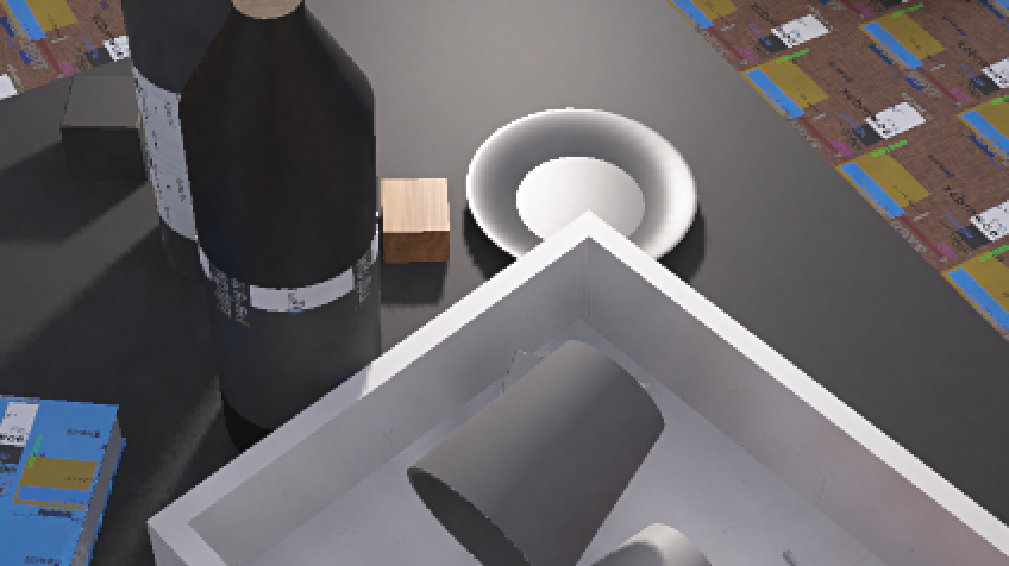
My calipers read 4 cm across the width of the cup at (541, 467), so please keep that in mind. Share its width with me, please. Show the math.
Actual span = 4.0 cm, as given
No estimate is needed, so the answer is 4.0 cm.
